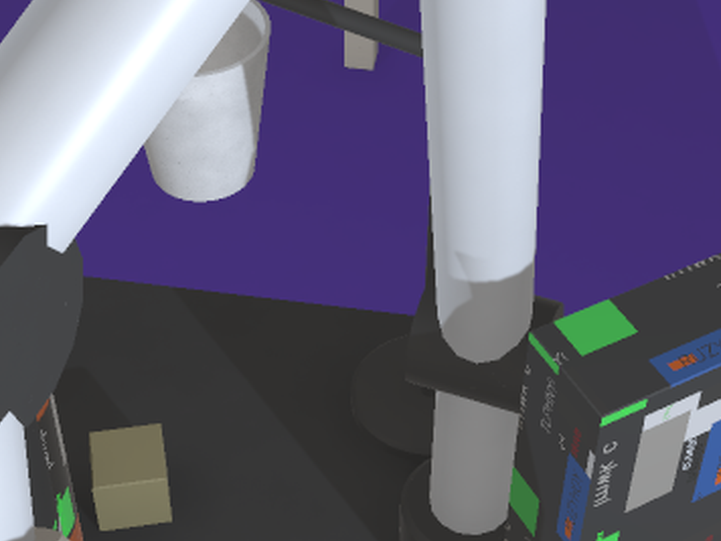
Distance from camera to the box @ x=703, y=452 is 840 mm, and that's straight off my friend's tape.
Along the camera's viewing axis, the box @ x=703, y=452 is 840 mm out.
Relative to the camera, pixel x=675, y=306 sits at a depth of 813 mm.
